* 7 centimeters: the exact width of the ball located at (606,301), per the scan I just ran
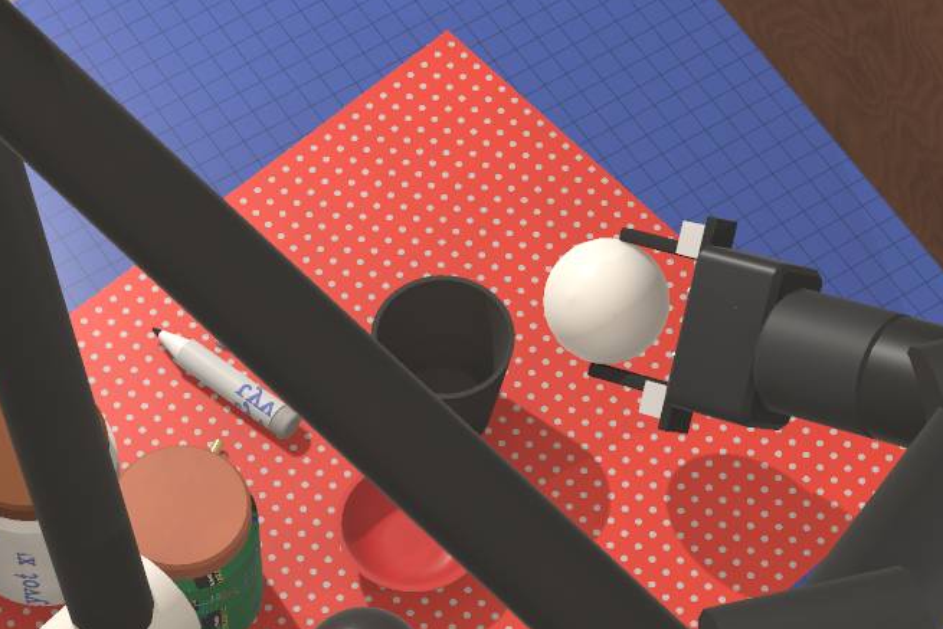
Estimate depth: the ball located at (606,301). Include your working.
Real size = 7.0 cm (from the question)
Endpoints: (544, 301), (668, 301)
Size in the image = 668 − 544 = 124 px
Focal length ≈ 3820 px
Depth = focal length × real size / size in the image = 3820 × 7.0 / 124 = 215.6 cm
